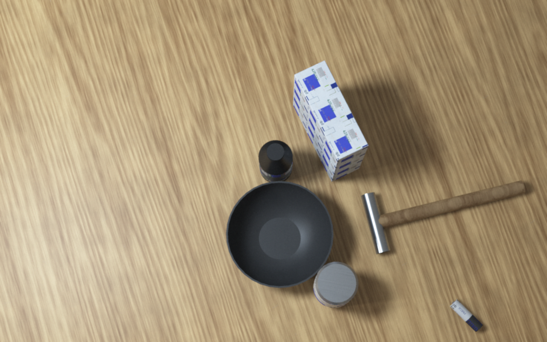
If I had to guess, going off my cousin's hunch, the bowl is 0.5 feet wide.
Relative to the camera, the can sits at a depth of 5.6 feet.
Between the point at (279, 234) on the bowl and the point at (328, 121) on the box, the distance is 0.9 feet.
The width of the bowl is 0.6 feet.
